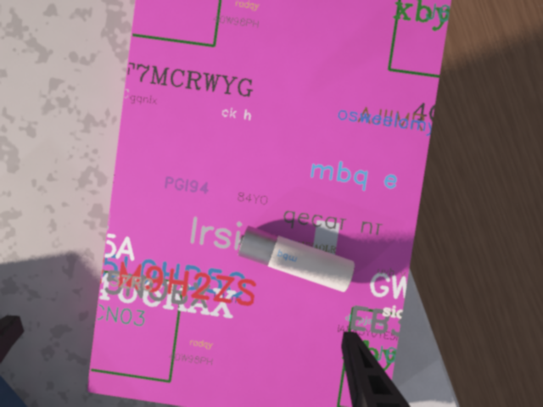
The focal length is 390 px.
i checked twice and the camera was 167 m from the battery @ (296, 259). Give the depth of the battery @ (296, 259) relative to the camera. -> 167 m can't be right. It looks like about 167 mm.
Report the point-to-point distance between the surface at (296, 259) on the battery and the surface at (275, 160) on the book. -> 46 mm
